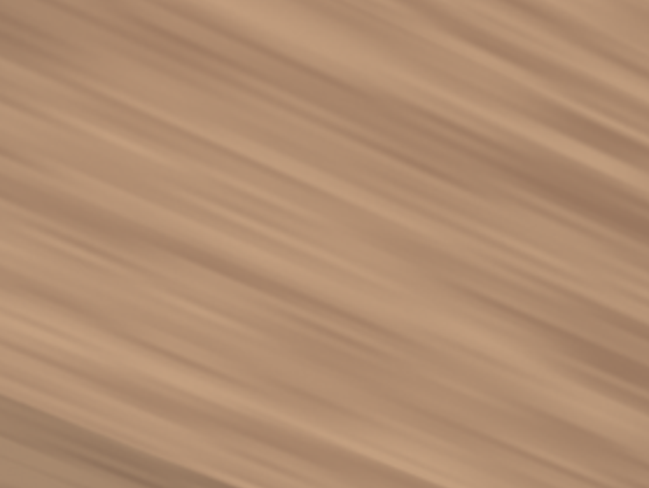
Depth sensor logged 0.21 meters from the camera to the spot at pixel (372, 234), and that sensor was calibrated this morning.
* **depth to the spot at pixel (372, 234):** 0.21 meters
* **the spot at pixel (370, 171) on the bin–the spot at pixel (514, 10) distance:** 0.032 meters
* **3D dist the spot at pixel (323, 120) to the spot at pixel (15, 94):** 0.045 meters
